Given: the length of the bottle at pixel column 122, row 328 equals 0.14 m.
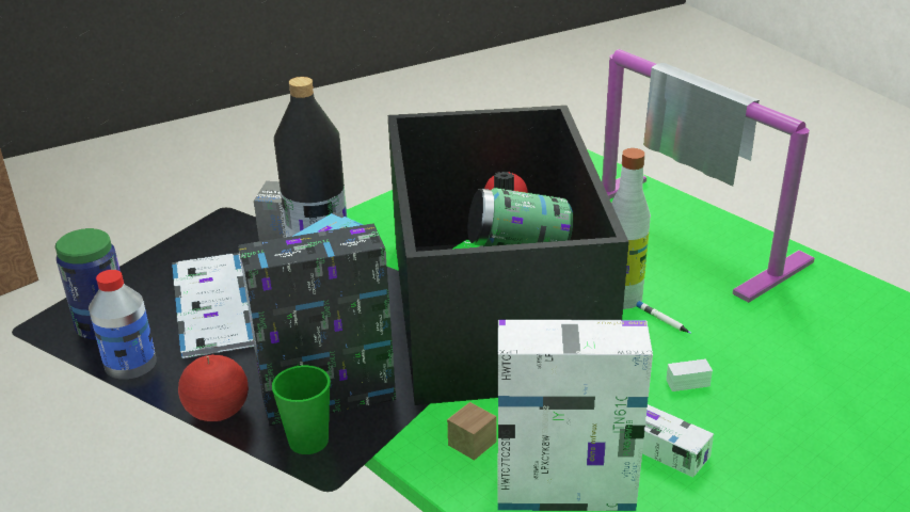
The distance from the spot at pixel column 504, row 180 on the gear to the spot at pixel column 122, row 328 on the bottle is 0.52 m.
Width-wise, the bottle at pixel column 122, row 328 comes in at 0.06 m.
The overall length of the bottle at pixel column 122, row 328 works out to 0.14 m.
